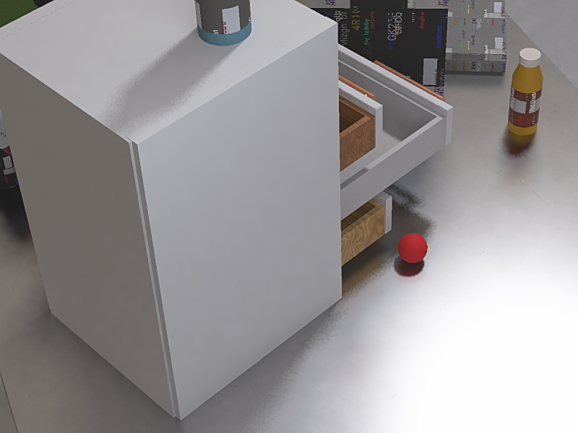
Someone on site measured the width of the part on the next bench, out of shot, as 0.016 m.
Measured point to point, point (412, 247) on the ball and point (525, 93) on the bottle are 0.32 m apart.
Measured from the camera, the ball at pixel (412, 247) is 1.68 m away.
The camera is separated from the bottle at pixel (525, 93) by 1.84 m.
